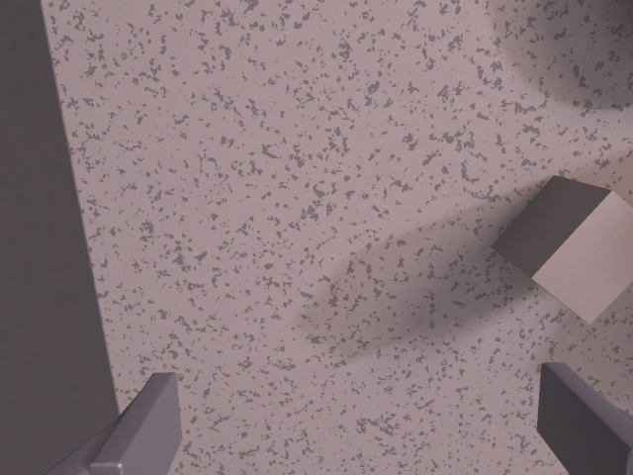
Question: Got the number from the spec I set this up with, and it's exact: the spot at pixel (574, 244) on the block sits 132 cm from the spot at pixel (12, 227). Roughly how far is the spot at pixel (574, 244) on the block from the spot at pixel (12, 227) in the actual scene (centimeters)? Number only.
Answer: 132

